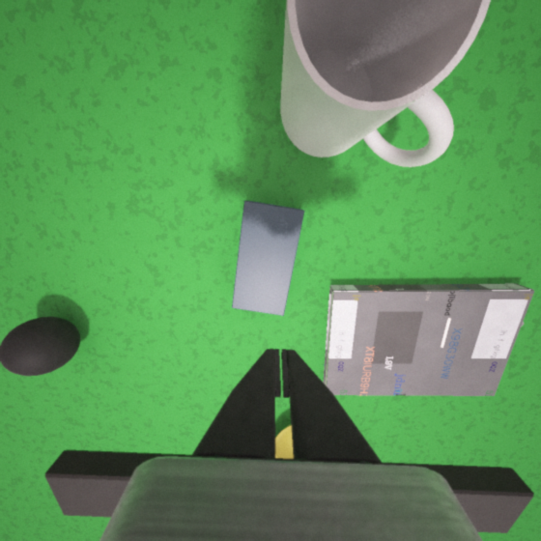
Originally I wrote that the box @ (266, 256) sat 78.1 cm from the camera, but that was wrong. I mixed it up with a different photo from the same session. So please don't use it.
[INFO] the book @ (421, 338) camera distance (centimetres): 22.3
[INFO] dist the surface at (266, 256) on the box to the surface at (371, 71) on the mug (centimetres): 15.9
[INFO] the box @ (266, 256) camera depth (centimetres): 18.9
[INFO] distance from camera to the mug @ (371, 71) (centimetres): 16.1
